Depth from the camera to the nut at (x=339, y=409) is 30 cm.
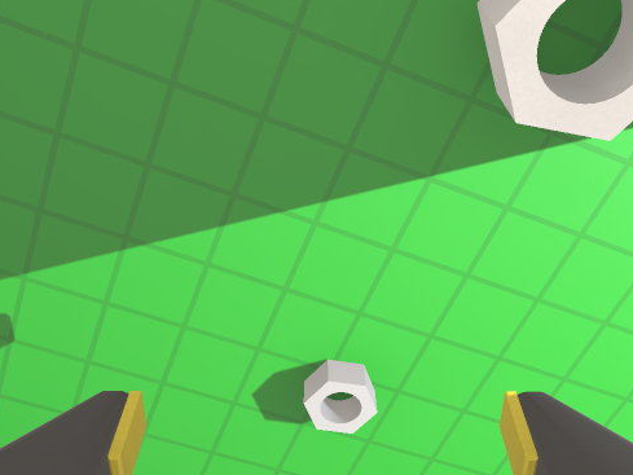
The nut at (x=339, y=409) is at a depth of 30 cm.
